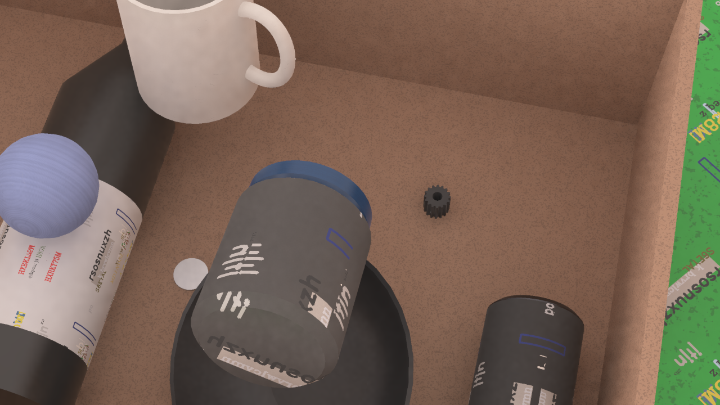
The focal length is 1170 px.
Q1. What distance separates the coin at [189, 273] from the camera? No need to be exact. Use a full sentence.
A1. The z-distance from the camera to the coin at [189, 273] is 33 inches.

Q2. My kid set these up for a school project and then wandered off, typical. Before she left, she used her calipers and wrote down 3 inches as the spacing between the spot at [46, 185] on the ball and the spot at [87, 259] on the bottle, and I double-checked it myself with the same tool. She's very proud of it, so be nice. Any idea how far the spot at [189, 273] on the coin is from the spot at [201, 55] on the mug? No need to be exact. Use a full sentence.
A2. Measured in 3D, the distance from the spot at [189, 273] on the coin to the spot at [201, 55] on the mug is 7 inches.

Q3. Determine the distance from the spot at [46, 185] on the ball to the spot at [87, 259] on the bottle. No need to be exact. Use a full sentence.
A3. Measured point to point, the spot at [46, 185] on the ball and the spot at [87, 259] on the bottle are 3 inches apart.

